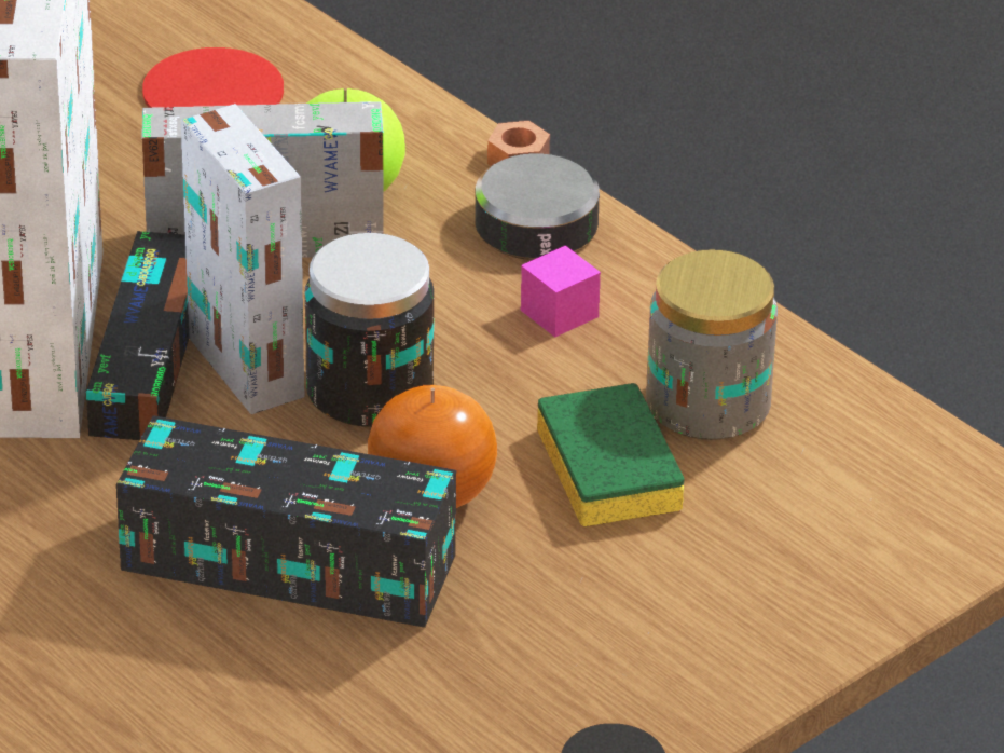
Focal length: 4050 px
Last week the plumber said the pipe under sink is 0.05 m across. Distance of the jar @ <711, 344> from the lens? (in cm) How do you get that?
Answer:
True size ≈ 8.0 cm
Edge pixels: (648, 342), (774, 348)
Size in pixels = √((774 - 648)² + (348 - 342)²) = 126 px
Depth = focal length × true size / size in pixels = 4050 × 8.0 / 126 = 257.1 cm
